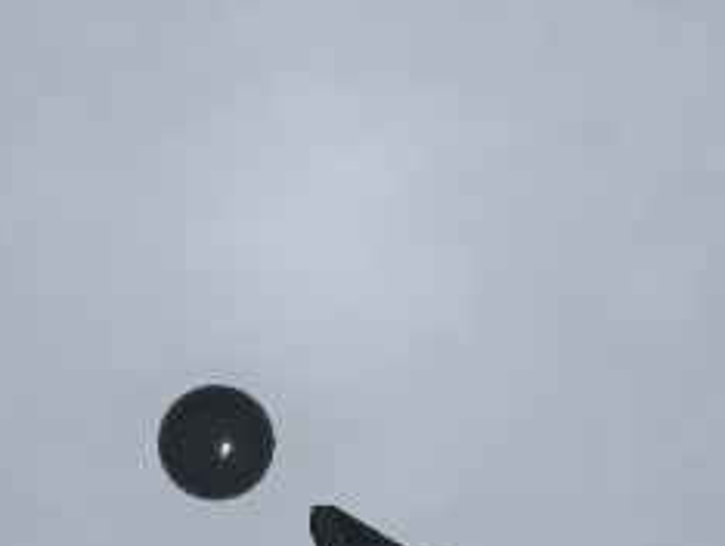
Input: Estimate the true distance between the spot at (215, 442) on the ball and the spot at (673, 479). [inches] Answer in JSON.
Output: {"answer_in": 8}
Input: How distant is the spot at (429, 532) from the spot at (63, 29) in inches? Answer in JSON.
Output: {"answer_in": 8}
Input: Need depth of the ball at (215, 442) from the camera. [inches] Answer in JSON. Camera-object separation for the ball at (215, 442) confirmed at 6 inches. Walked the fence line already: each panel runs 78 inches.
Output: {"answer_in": 6}
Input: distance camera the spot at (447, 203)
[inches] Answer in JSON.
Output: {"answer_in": 8}
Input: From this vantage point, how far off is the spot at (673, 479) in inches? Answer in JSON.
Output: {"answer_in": 10}
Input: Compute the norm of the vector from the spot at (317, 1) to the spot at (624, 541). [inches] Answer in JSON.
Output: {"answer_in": 10}
